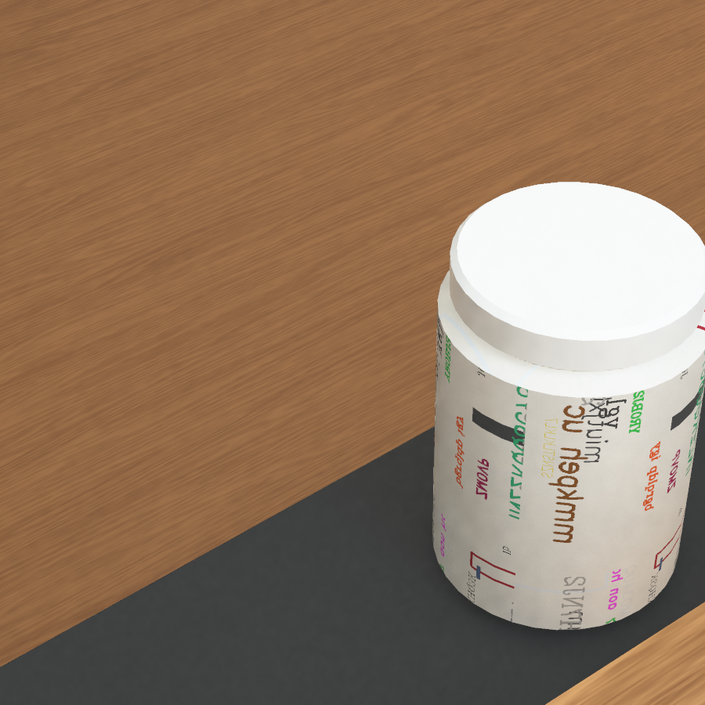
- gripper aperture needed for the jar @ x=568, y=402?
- 80 mm.
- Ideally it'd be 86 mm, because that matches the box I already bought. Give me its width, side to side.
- 80 mm.
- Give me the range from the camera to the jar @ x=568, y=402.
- 481 mm.
